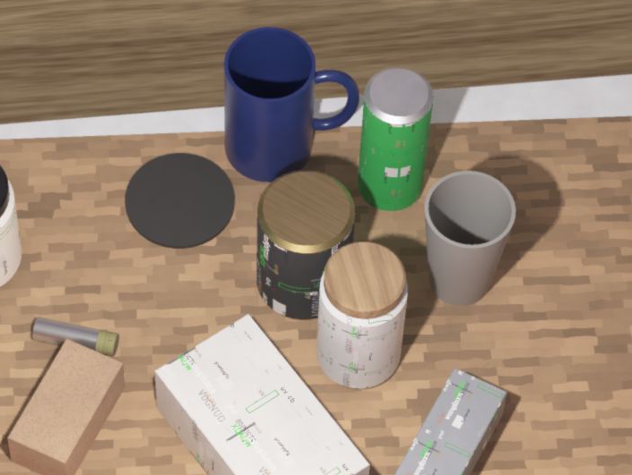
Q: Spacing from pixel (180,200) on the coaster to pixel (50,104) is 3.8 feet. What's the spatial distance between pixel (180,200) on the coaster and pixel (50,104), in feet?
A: 3.8 feet
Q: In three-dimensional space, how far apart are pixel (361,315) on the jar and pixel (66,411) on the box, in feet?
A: 1.1 feet
